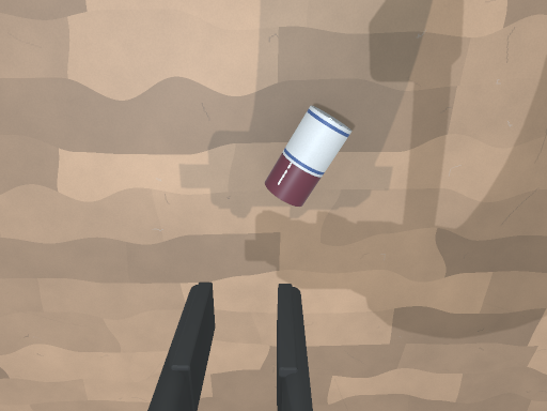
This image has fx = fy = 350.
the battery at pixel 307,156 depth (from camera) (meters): 0.179
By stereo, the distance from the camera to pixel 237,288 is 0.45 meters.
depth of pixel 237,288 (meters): 0.45
